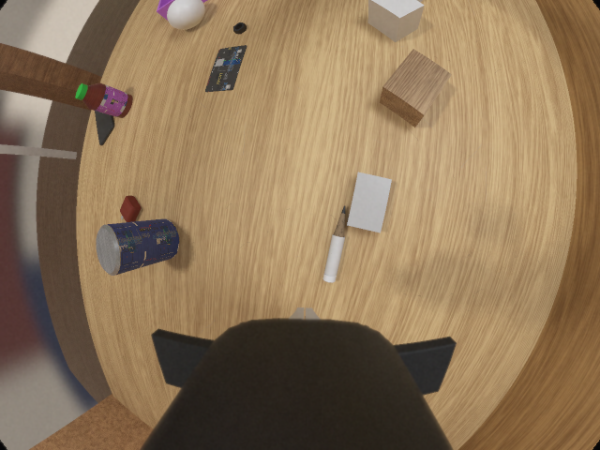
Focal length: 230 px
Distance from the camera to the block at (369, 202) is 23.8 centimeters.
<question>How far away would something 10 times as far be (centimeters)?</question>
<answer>238 centimeters.</answer>
